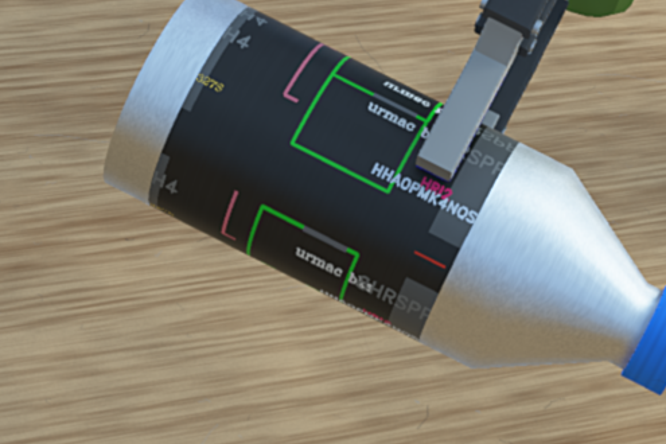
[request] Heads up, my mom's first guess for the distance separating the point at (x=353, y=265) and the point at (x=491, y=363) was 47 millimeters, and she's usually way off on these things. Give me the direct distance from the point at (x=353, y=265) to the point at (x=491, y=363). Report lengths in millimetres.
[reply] Looks like 51 millimeters.
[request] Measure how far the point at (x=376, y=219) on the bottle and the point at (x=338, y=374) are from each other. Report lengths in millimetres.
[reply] Approximately 186 millimeters.
